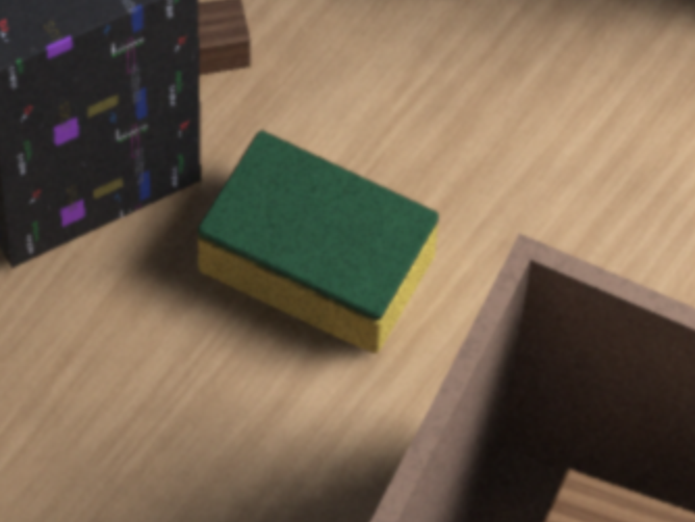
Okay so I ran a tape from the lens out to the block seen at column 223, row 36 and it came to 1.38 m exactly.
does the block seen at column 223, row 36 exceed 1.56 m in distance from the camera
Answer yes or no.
No
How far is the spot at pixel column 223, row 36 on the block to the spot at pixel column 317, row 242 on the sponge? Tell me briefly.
0.1 m
